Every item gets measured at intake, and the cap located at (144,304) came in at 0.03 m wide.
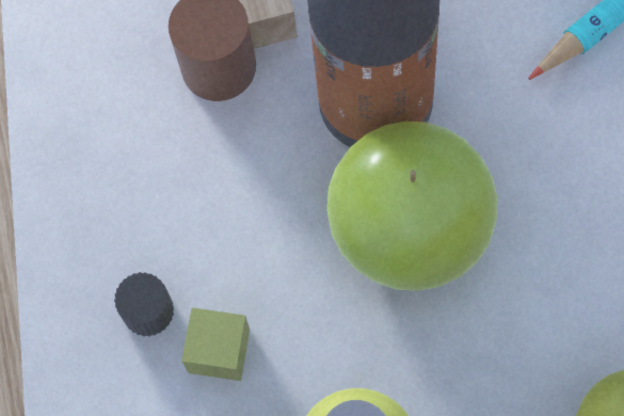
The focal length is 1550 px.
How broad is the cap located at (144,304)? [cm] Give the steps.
Real size ≈ 3.0 cm (from the question)
Answer: 3.0 cm
